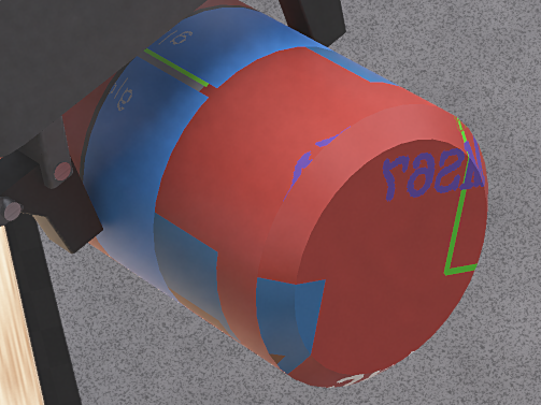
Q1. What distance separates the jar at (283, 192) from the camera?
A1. Approximately 24.2 inches

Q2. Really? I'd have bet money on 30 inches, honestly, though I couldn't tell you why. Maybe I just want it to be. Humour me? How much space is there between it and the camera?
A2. Approximately 24.2 inches

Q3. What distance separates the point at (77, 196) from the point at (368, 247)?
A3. Approximately 2.8 inches

